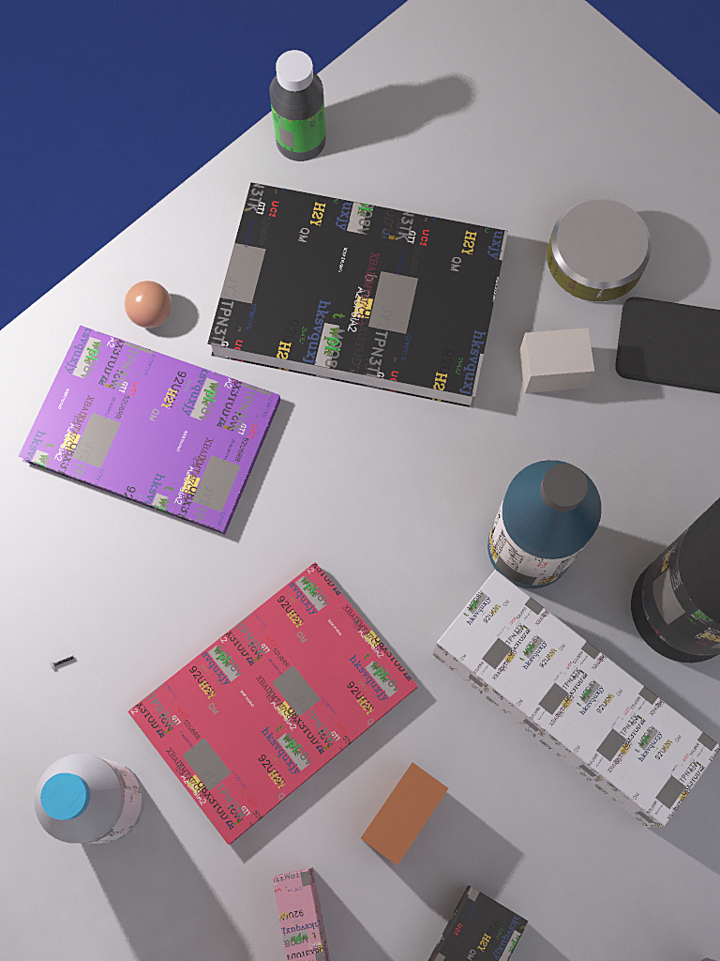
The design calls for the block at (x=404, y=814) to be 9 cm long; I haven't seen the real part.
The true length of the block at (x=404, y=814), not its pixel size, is 7 cm.
